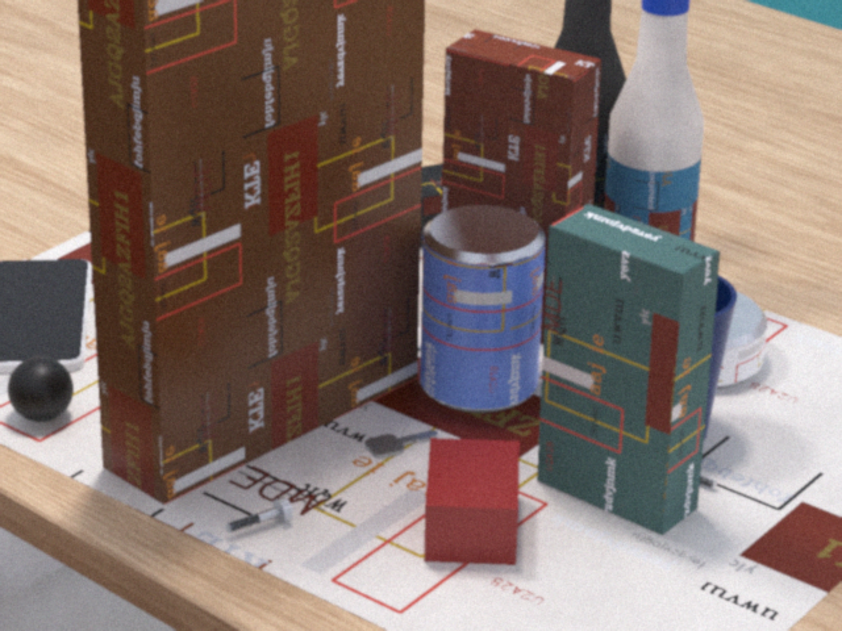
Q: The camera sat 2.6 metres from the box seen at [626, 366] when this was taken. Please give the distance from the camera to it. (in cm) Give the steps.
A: Depth: about 260.0 cm, as given
There's nothing to calculate: the depth is 260.0 cm.
